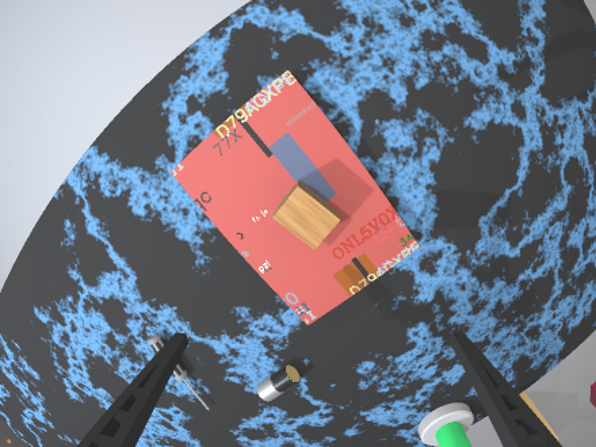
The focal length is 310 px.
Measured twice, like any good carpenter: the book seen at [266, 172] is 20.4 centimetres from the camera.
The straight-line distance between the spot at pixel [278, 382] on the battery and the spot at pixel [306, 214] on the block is 15.9 centimetres.
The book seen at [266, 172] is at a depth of 20.4 centimetres.
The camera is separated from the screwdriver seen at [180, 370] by 25.6 centimetres.
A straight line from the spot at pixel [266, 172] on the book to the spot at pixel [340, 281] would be 9.5 centimetres long.
